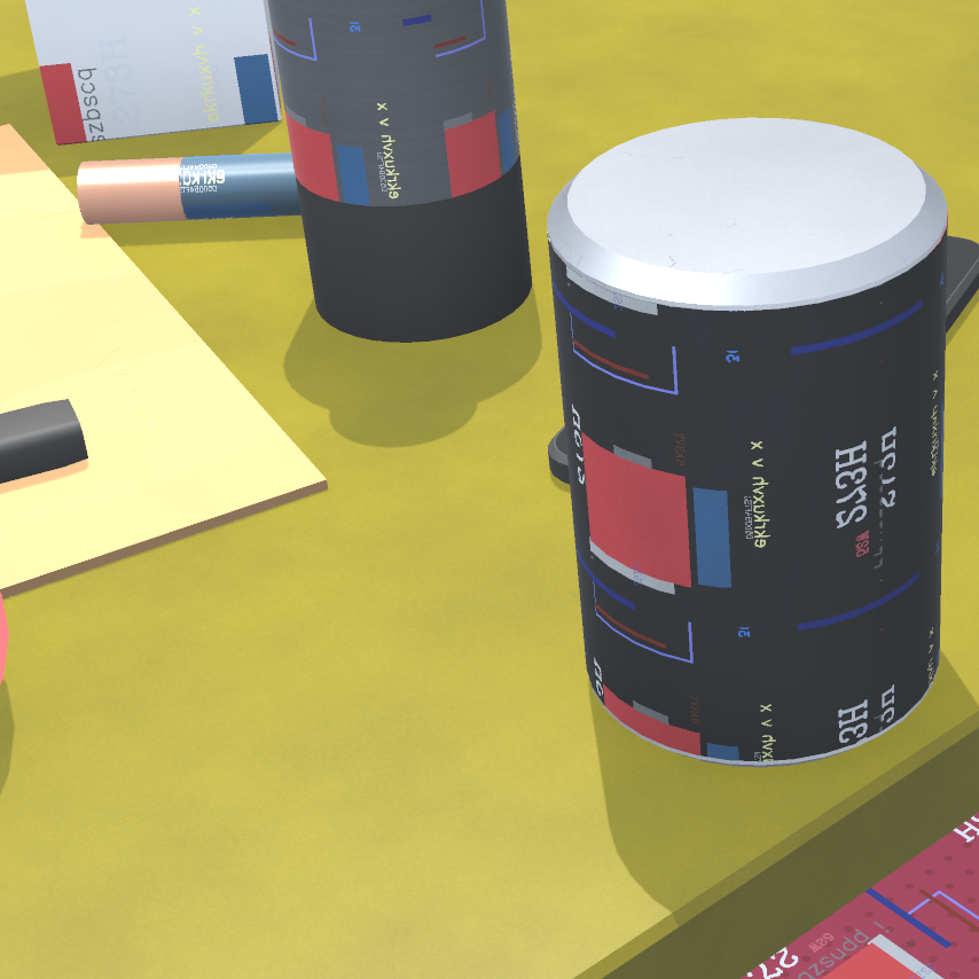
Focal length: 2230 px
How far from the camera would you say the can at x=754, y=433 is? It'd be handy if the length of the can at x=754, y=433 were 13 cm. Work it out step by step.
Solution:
Actual size ≈ 12.6 cm
Edges: (748, 118), (748, 766)
Size in the image = 766 - 118 = 648 px
Distance from the camera = focal length * actual size / size in the image = 2230 * 12.6 / 648 = 43.4 cm
